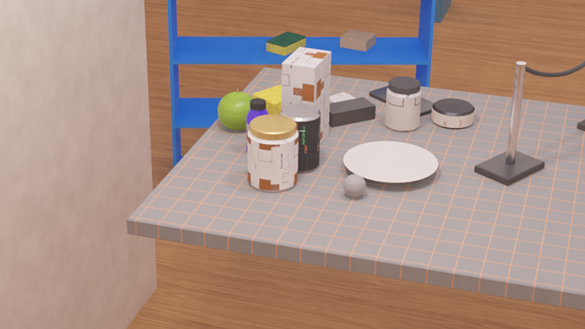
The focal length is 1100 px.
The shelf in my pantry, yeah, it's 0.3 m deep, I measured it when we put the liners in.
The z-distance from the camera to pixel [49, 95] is 2.1 m.
